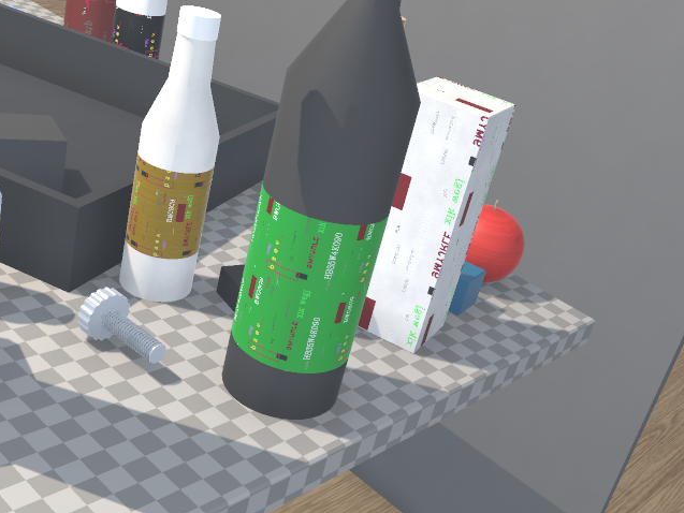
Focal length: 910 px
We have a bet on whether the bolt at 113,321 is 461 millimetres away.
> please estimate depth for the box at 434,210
About 715 millimetres.
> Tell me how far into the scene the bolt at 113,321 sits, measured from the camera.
657 millimetres.
